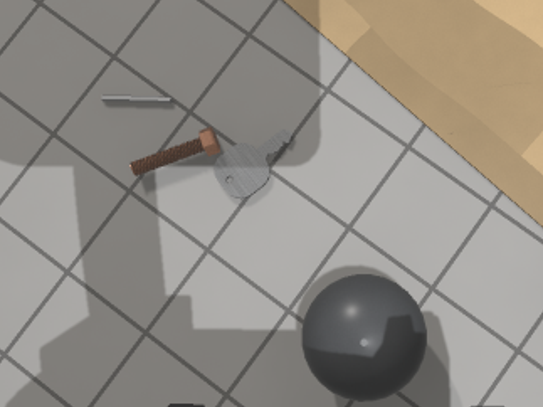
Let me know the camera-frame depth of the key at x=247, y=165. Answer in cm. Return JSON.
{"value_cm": 32.5}

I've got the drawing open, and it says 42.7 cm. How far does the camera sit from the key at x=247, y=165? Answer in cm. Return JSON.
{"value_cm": 42.7}

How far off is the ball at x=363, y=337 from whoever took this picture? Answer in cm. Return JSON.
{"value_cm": 33.3}

